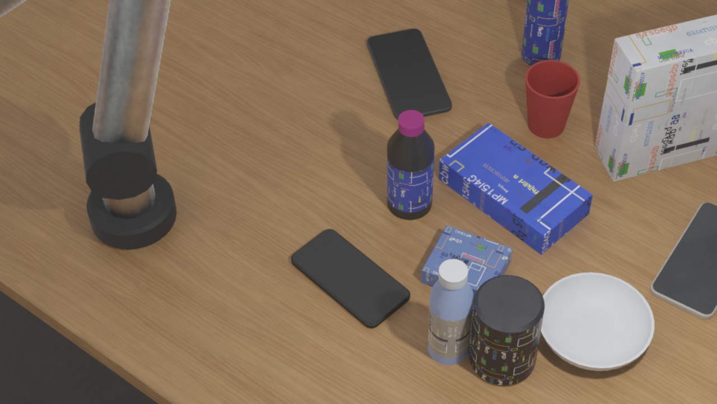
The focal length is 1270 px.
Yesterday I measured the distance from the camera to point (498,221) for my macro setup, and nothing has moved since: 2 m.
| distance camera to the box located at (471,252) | 1.9 m |
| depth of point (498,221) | 2 m |
